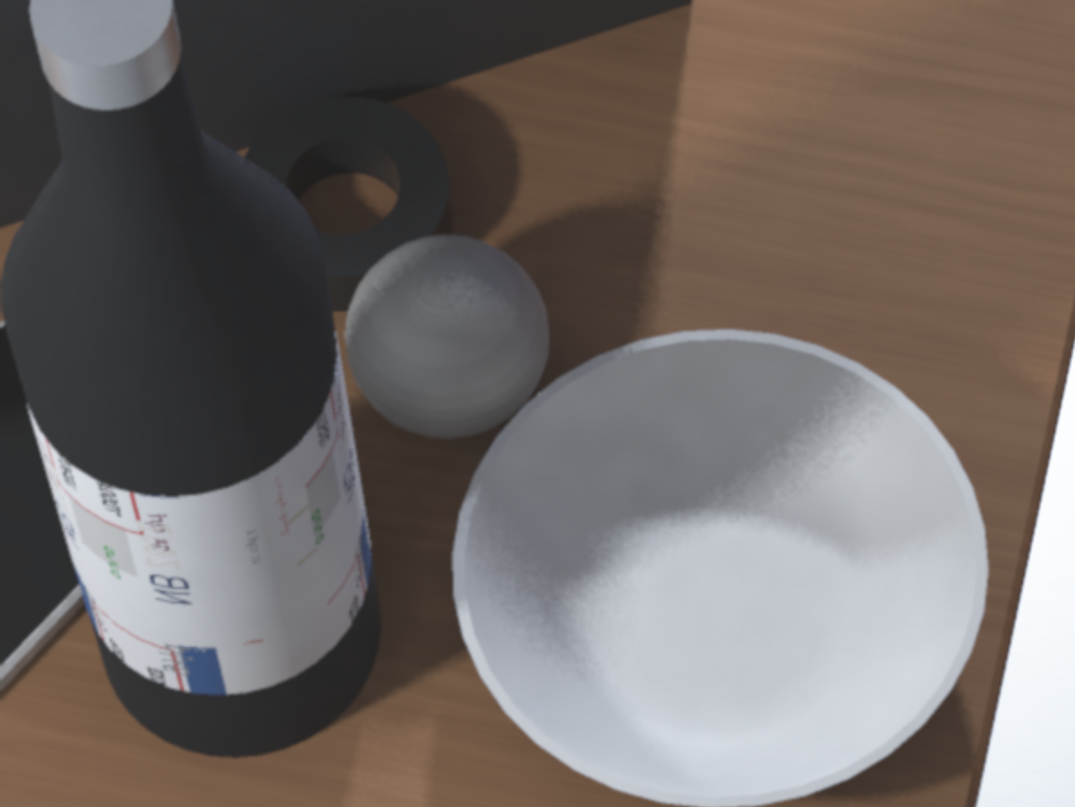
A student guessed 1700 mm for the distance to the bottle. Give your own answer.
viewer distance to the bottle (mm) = 1022
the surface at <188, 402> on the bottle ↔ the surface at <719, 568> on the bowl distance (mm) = 228
